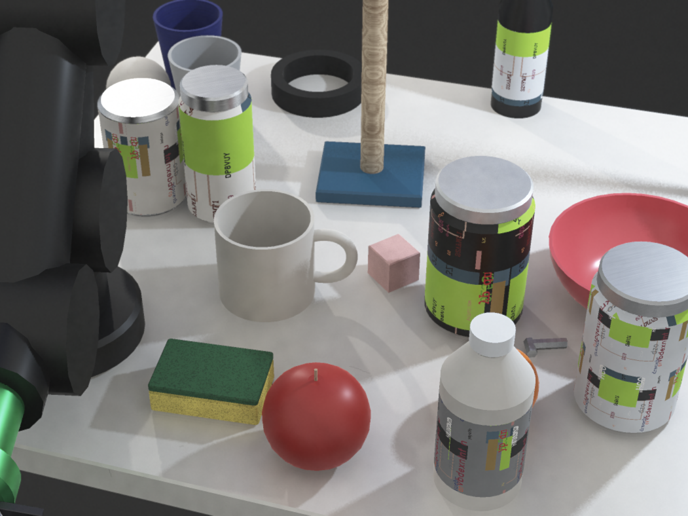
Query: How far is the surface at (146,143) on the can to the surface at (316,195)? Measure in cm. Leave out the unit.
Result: 17
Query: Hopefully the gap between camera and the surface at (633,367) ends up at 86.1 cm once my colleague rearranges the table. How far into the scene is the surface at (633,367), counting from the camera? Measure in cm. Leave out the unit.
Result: 91.3
